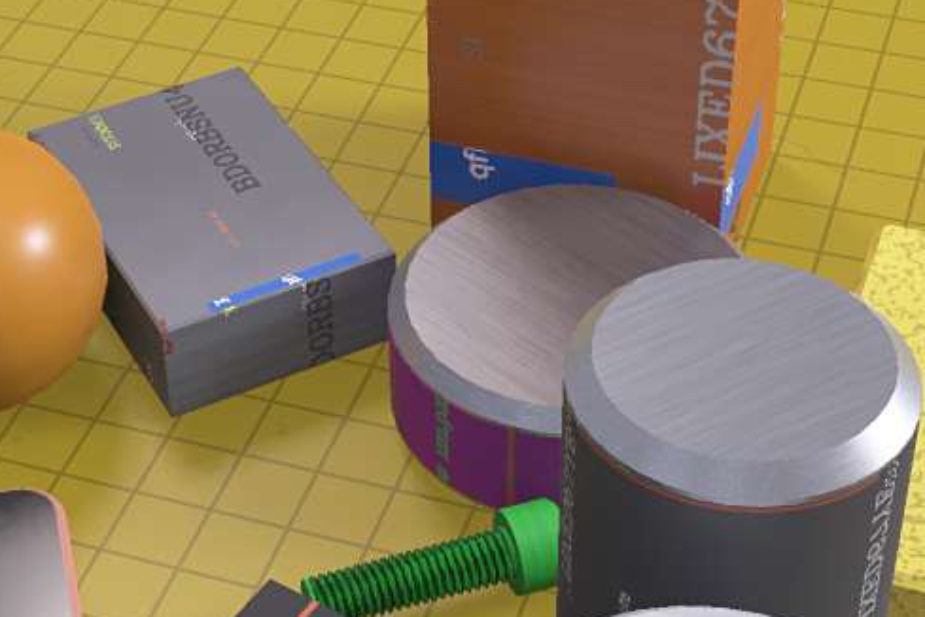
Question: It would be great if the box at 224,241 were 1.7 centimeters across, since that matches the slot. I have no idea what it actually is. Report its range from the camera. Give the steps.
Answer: Physical span ~ 6.1 cm
Opposite edges: (107, 279), (335, 181)
Span in the image = sqrt((335 - 107)**2 + (279 - 181)**2) = 248 px
Focal length ~ 2240 px
Distance from the camera = focal length * physical span / span in the image = 2240 * 6.1 / 248 = 55.1 cm
